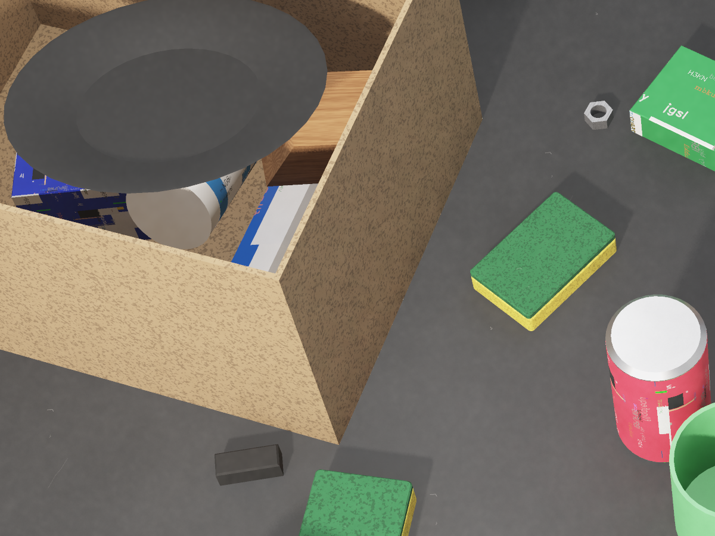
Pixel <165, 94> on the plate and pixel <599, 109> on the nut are 0.35m apart.
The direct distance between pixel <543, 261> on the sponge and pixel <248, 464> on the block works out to 0.26m.
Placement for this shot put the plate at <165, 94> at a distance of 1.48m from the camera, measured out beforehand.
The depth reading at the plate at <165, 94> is 1.48m.
